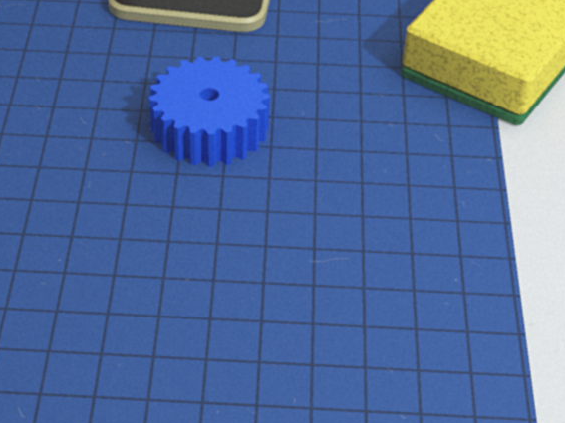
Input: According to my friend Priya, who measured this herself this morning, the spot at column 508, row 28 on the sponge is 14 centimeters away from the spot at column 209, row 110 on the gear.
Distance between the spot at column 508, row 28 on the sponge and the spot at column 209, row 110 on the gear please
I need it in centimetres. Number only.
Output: 14
